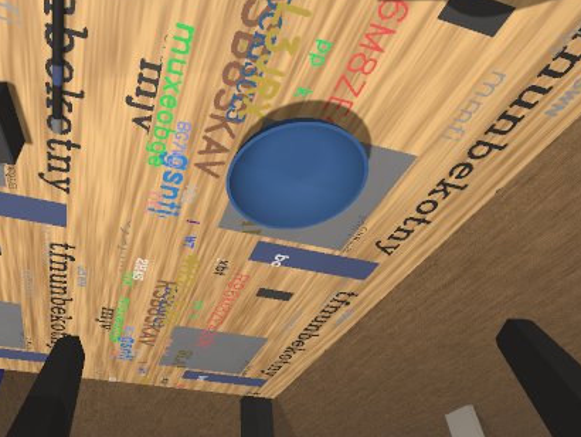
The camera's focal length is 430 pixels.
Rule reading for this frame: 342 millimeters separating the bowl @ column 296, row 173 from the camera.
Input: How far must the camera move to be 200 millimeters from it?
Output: 142 millimeters.
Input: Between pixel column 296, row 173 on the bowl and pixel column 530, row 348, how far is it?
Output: Approx. 264 millimeters.
